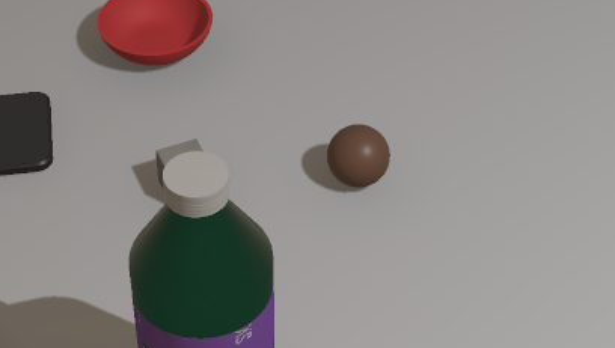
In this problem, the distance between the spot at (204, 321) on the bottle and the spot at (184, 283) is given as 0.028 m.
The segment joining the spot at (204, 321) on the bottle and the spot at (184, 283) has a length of 0.028 m.
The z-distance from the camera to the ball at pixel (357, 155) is 1.141 m.
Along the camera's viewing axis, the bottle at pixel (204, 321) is 0.865 m out.
